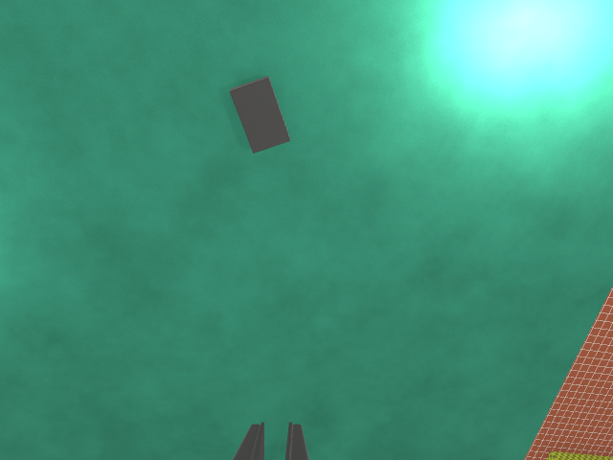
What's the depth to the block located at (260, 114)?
Around 12 in.

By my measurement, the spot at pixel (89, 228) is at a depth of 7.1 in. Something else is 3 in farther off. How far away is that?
10.1 in.

